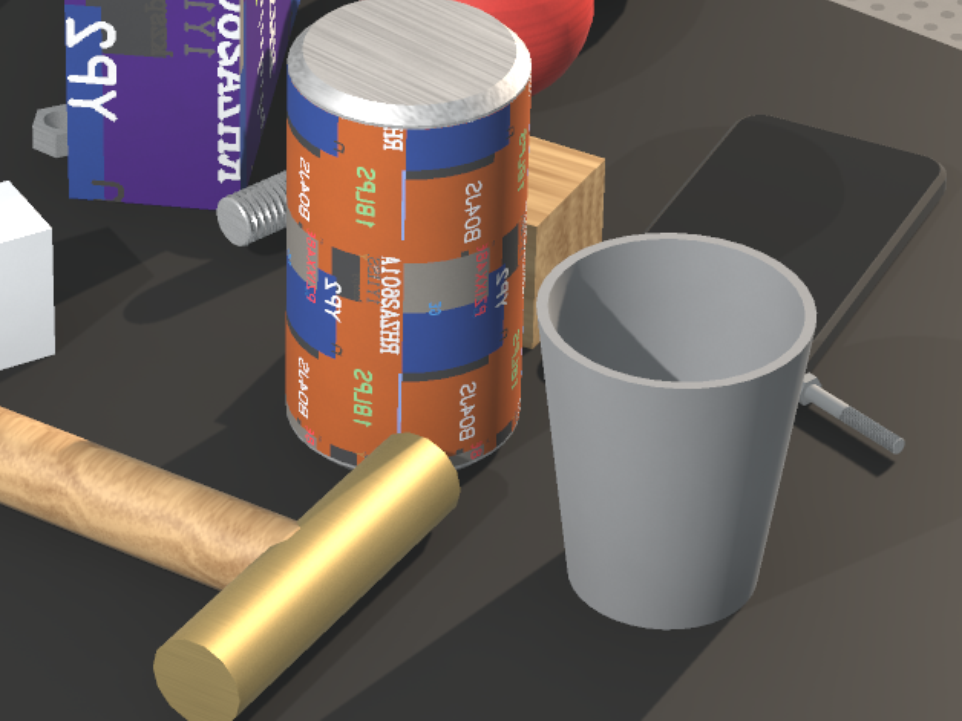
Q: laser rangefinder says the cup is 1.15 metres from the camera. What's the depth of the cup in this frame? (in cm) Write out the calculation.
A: Depth = 115.0 cm (given)
So the depth is 115.0 cm.
